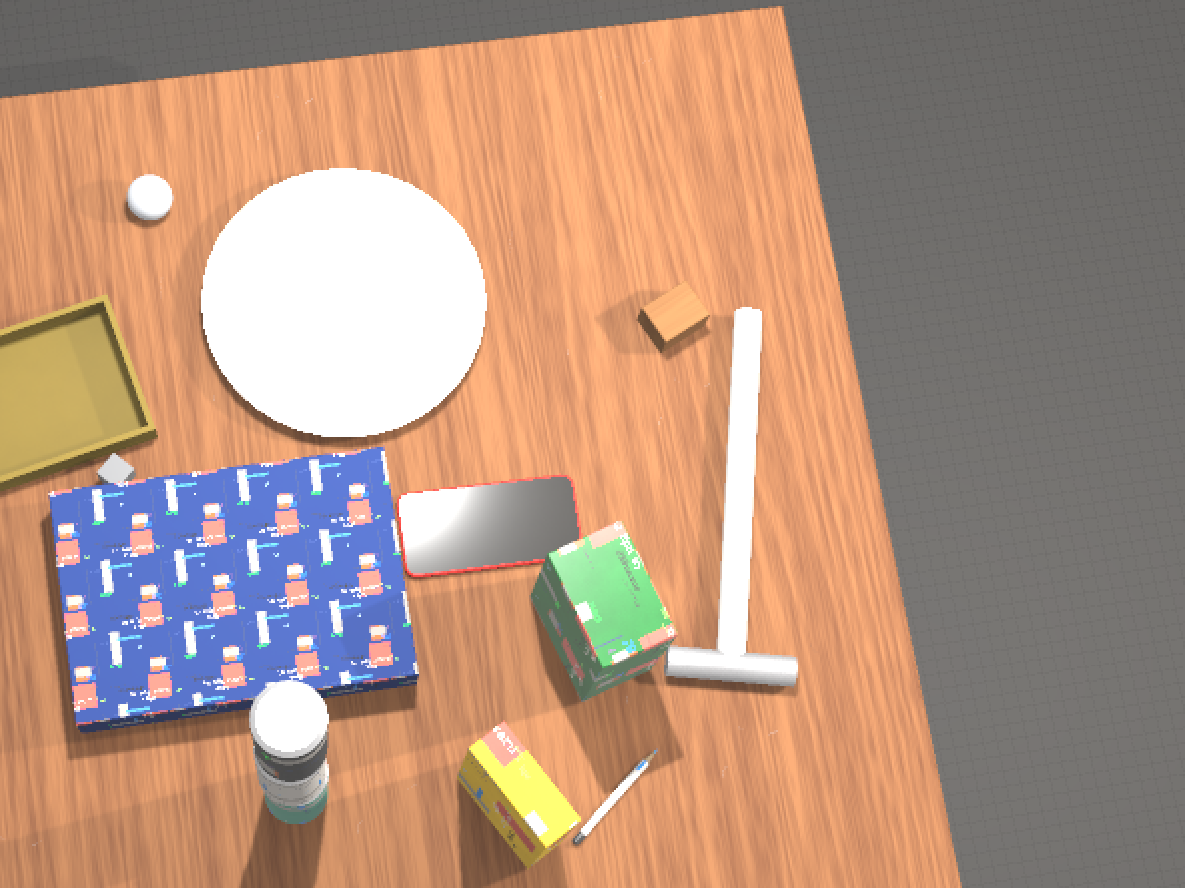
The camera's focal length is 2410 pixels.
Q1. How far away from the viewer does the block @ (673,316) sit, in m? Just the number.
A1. 2.12

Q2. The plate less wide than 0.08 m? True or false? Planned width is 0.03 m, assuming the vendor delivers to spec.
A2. False

